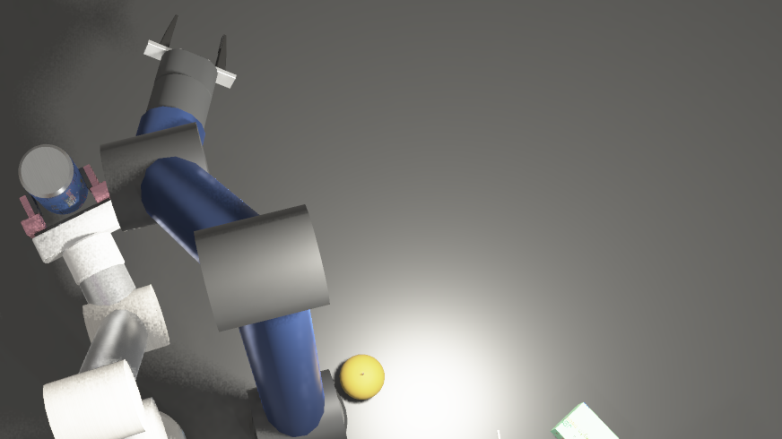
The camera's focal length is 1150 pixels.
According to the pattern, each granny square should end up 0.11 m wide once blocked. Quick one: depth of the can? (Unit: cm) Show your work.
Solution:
Physical span ≈ 6.2 cm
Endpoints: (35, 198), (72, 161)
Span in pixels = sqrt((72 - 35)^2 + (198 - 161)^2) = 52 px
Distance = focal length * physical span / span in pixels = 1150 * 6.2 / 52 = 137.1 cm
